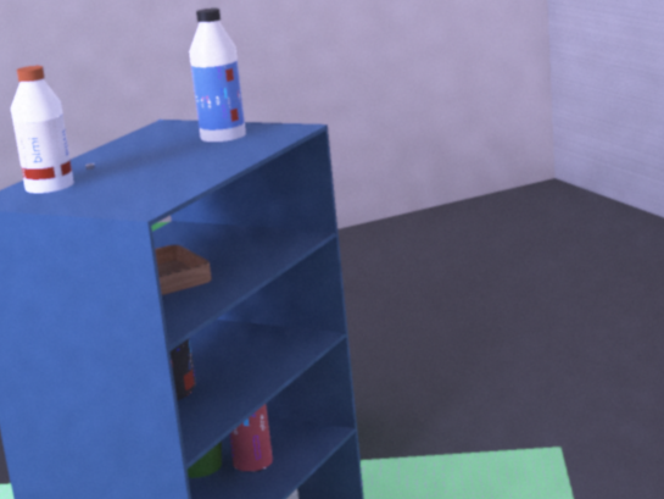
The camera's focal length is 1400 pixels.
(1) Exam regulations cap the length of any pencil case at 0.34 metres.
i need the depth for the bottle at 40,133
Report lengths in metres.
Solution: 1.63 metres
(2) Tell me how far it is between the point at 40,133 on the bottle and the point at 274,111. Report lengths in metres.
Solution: 3.94 metres
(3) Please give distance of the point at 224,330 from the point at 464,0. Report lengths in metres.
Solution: 4.03 metres
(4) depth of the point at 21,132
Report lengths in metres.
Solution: 1.63 metres
